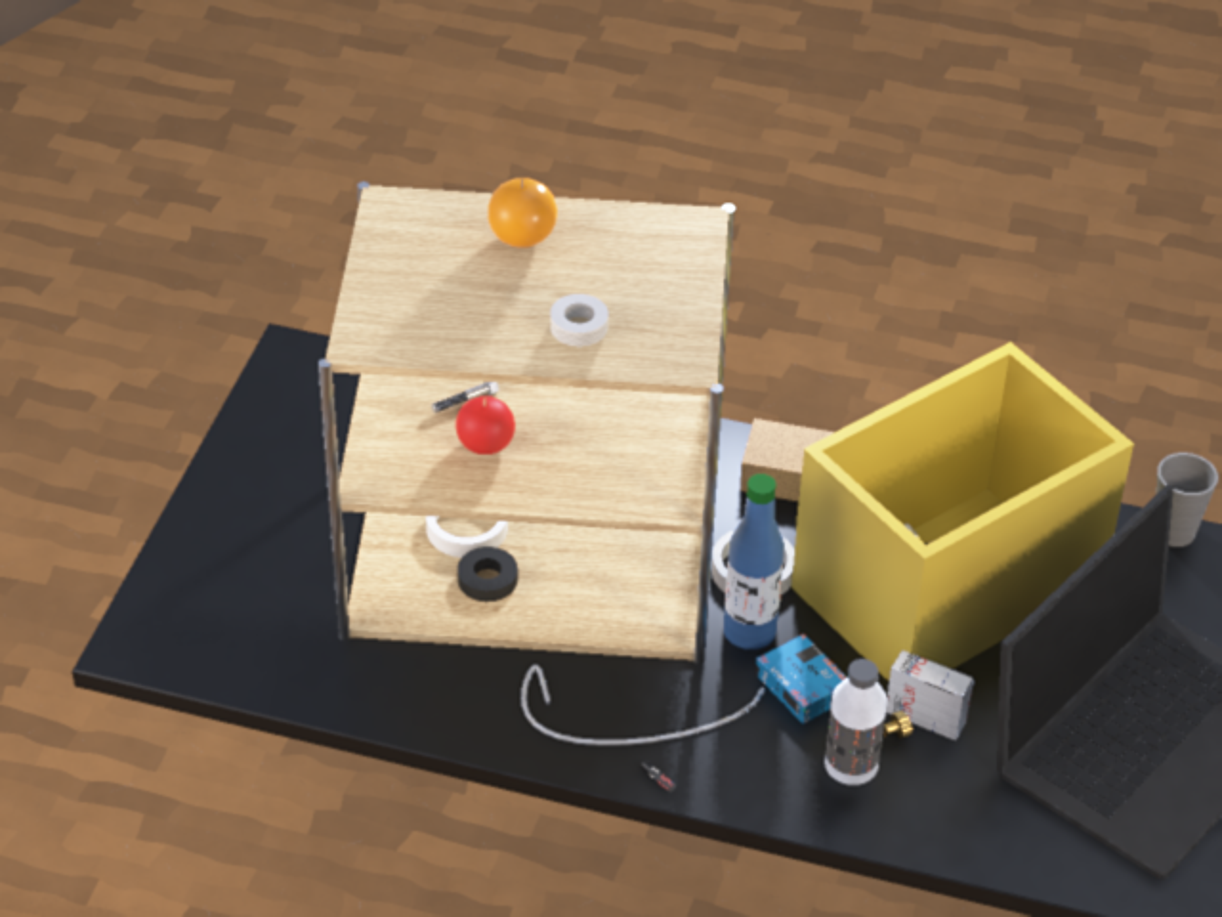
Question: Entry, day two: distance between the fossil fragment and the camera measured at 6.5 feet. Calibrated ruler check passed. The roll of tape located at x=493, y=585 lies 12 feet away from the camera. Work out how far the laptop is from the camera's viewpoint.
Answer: That's 11.7 feet.

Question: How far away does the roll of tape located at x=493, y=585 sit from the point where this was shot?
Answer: It's 12 feet away.

